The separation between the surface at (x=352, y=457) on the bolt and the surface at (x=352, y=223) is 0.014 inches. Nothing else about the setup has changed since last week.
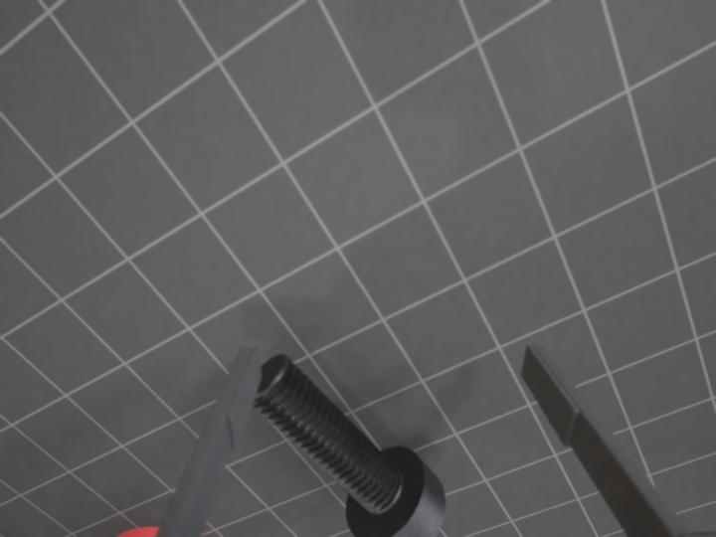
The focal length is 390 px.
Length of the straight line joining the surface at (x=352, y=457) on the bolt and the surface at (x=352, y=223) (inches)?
0.014 inches can't be right. It looks like about 2.6 inches.

